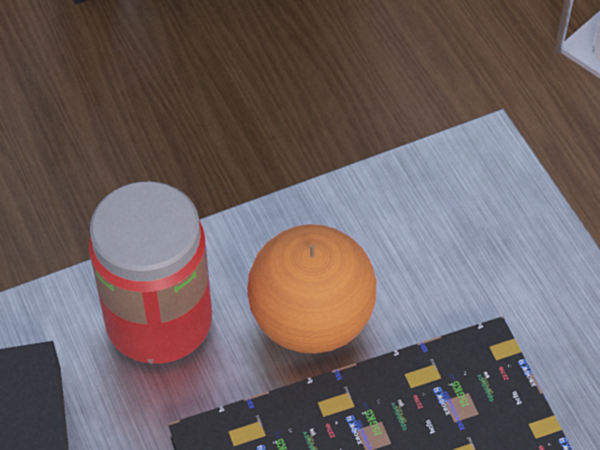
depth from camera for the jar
82.2 cm
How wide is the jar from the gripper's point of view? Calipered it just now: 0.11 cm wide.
About 6.6 cm, going by the photo. Is 0.11 cm a typo?
